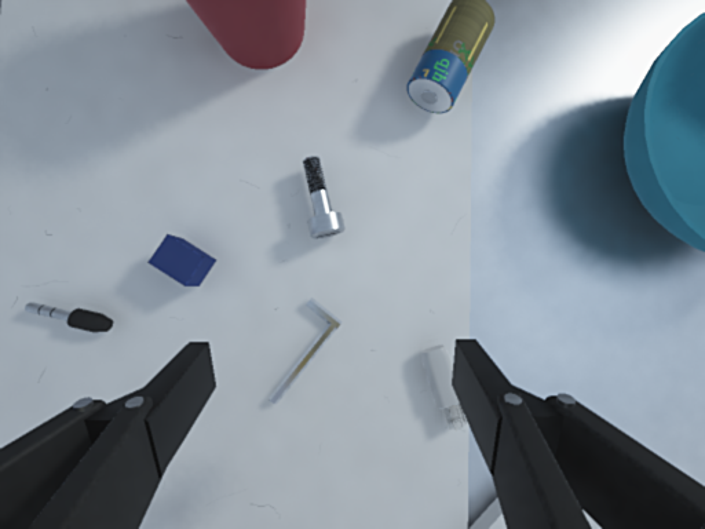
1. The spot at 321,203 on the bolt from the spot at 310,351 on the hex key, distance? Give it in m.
0.095m.
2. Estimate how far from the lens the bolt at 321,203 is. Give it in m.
0.21m.
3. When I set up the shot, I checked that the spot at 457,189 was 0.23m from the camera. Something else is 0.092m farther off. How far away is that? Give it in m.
0.322m.
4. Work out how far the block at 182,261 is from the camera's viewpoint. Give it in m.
0.2m.
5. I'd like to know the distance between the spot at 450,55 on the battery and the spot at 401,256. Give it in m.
0.125m.
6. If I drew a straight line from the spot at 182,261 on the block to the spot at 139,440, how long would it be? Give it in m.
0.127m.
